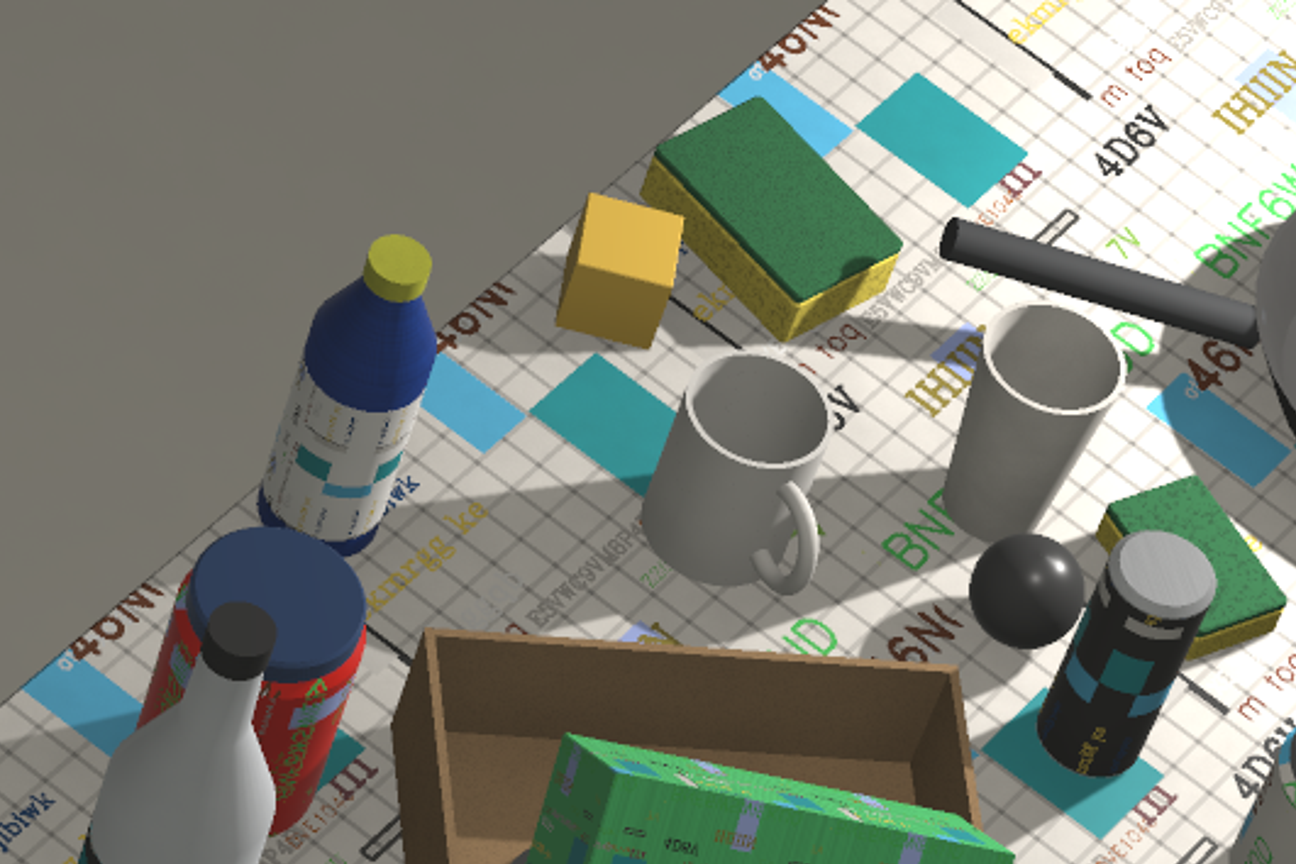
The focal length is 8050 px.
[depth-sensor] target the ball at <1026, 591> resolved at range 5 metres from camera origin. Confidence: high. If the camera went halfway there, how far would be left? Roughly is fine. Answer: 2.5 metres.
